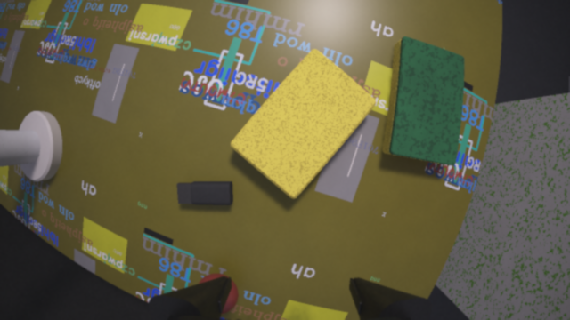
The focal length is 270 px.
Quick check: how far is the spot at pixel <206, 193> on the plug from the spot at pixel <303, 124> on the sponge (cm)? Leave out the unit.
10.7

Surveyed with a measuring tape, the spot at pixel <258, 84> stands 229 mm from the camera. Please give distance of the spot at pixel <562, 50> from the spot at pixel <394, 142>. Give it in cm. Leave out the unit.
157.8

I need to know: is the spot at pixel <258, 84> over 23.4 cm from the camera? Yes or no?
no

